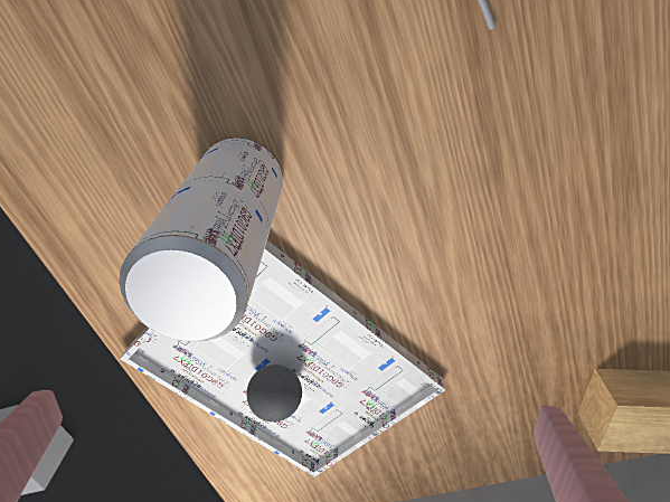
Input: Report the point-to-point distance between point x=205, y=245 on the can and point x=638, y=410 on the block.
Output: 0.34 m
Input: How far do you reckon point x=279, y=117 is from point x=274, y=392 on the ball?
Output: 0.194 m
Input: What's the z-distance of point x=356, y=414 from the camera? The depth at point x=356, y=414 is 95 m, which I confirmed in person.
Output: About 0.417 m, going by the photo. Is 95 m a typo?
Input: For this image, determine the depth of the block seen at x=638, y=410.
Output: 0.358 m
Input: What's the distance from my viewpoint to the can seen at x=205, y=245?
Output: 0.19 m
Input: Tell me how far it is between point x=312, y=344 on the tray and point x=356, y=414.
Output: 0.084 m
